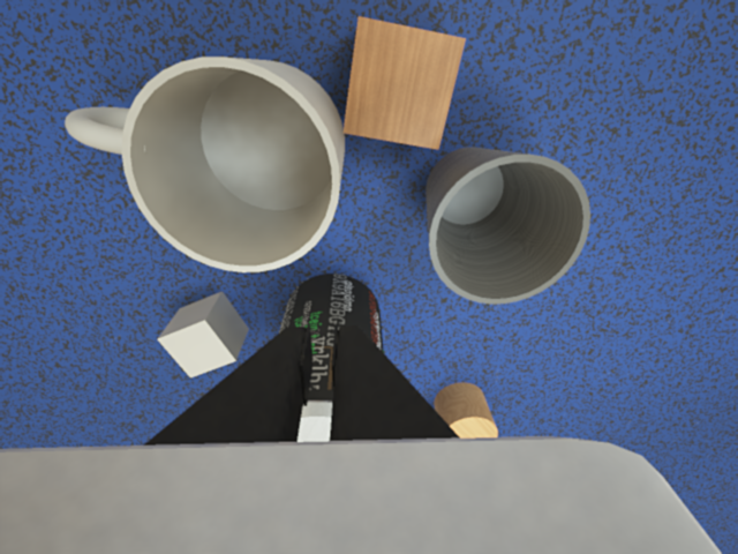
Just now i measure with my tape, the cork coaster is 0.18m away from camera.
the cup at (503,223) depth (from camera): 0.229m
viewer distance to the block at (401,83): 0.17m
